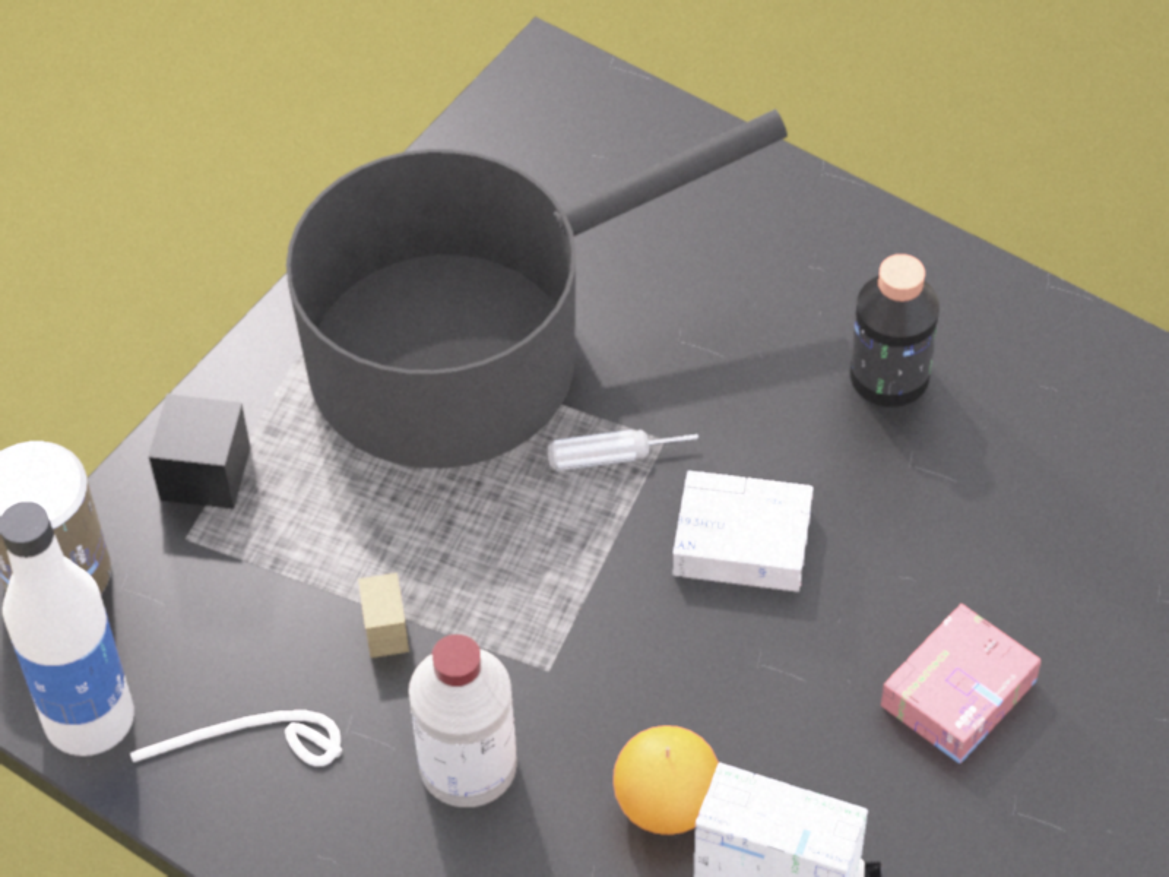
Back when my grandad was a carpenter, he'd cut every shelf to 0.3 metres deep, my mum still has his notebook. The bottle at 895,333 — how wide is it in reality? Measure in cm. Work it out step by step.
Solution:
Depth ≈ 188.2 cm
Opposite edges: (855, 326), (935, 335)
Size in the image = √((935 - 855)² + (335 - 326)²) = 81 px
Focal length ≈ 2720 px
True size = depth × size in the image / focal length = 188.2 × 81 / 2720 = 5.6 cm
